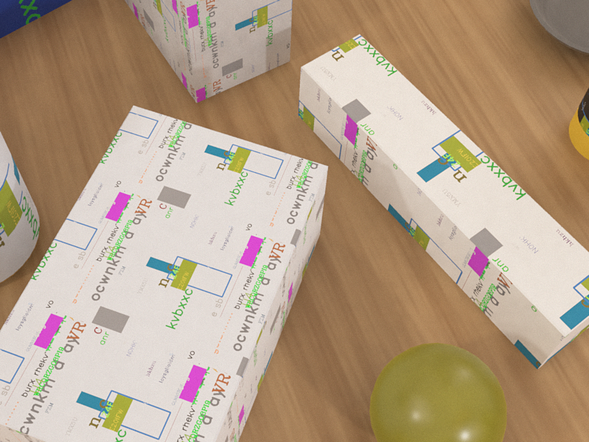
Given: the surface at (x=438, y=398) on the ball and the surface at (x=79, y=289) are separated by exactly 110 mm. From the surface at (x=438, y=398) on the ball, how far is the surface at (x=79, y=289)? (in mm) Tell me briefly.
110 mm
